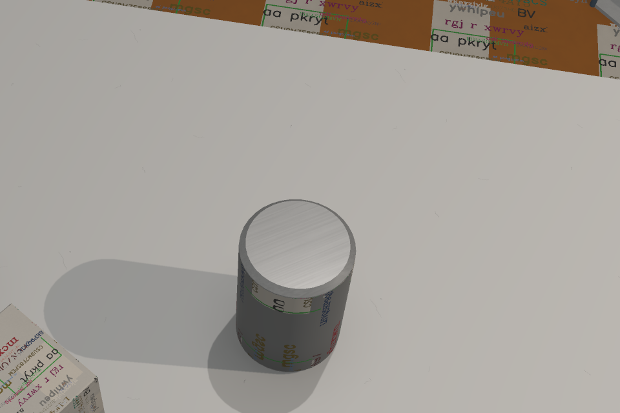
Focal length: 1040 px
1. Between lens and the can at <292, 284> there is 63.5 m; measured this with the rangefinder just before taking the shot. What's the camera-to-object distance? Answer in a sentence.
That 63.5 m doesn't fit this picture. I'd estimate 63.5 centimeters.
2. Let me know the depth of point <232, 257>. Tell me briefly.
Around 77.3 centimeters.
